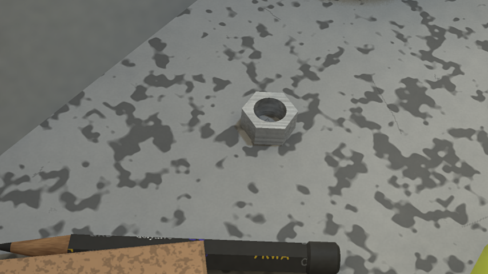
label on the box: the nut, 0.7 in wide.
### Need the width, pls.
0.7 in

